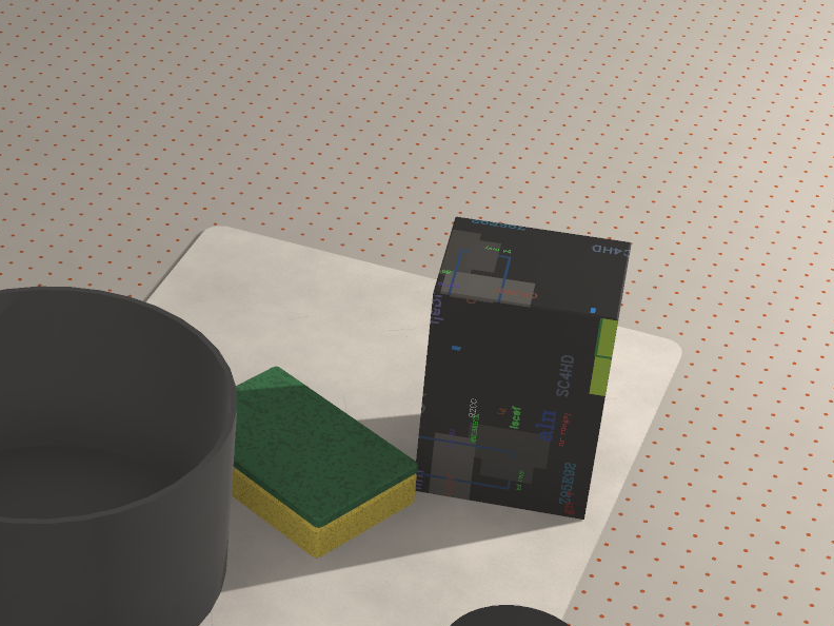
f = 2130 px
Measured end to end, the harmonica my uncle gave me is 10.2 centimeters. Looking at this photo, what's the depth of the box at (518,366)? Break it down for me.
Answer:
Actual span ≈ 13.3 cm
Edges: (492, 503), (539, 228)
Span in pixels = √((539 − 492)² + (503 − 228)²) = 279 px
Depth = focal length × actual span ÷ span in pixels = 2130 × 13.3 ÷ 279 = 101.5 cm
